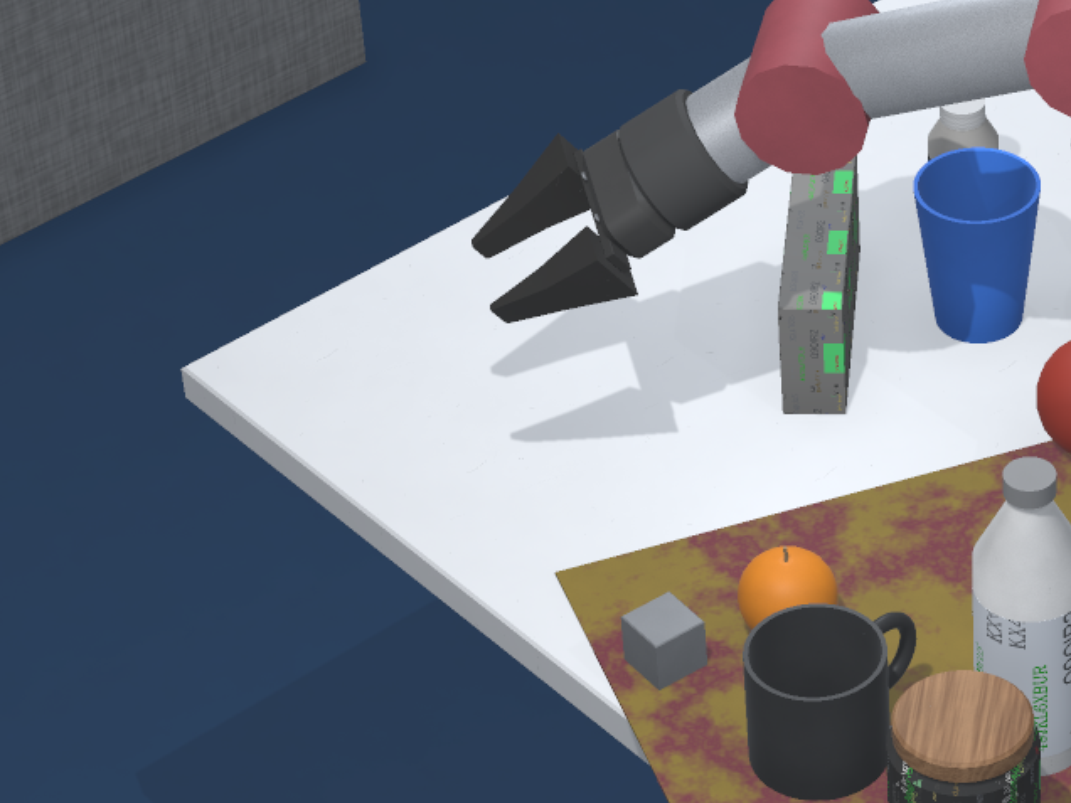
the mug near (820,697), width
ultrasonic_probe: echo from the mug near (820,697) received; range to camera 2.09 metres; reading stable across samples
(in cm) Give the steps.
Depth = 209.0 cm (given)
Endpoints: (745, 694), (888, 710)
Size in the image = sqrt((888 - 745)^2 + (710 - 694)^2) = 144 px
Focal length: about 4650 px
Real size = depth * size in the image / focal length = 209.0 * 144 / 4650 = 6.5 cm
